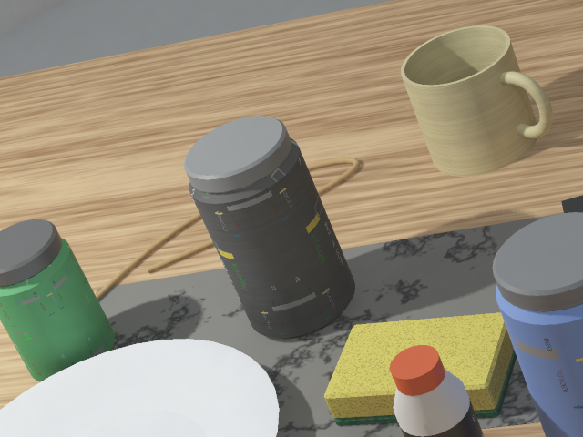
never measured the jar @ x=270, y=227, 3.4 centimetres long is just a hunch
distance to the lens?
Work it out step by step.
True size ≈ 16.1 cm
Opposite edges: (223, 125), (318, 330)
Size in pixels = √((318 − 223)² + (330 − 125)²) = 226 px
Focal length ≈ 1620 px
Depth = focal length × true size / size in pixels = 1620 × 16.1 / 226 = 115.4 cm
